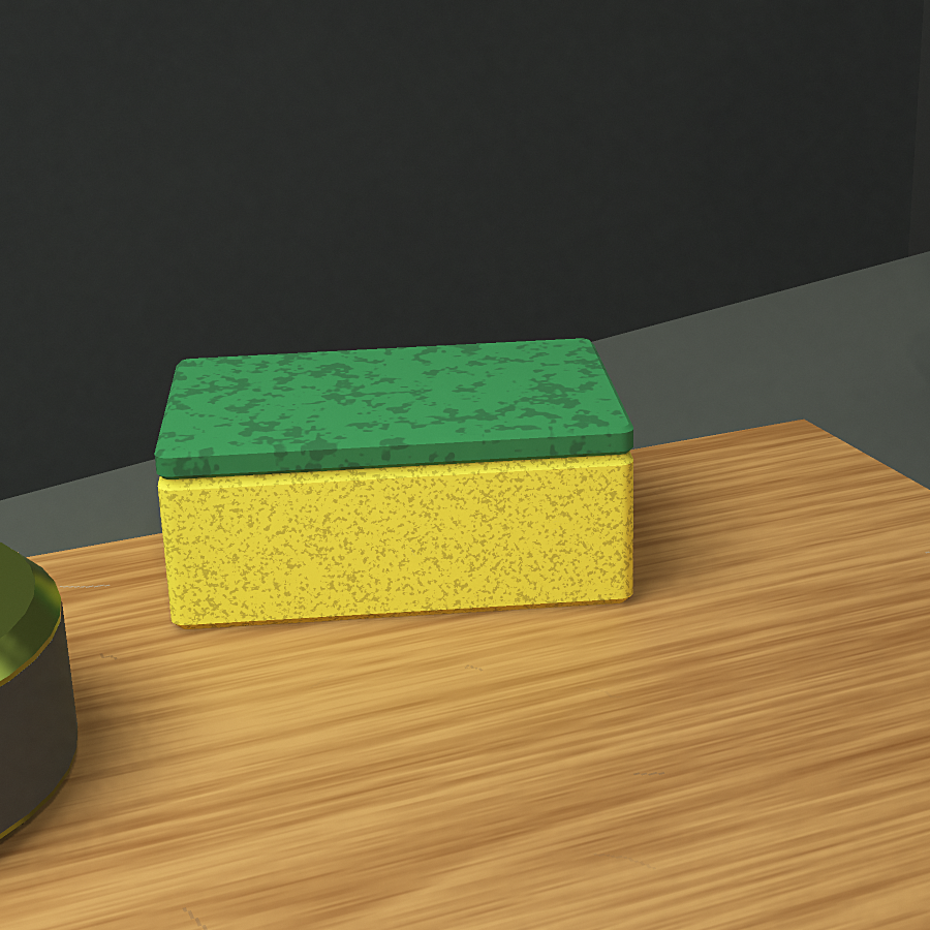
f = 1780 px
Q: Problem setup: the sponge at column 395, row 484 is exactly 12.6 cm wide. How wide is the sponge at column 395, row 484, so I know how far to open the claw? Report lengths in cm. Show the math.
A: Physical size = 12.6 cm (as stated)
So the width is 12.6 cm.
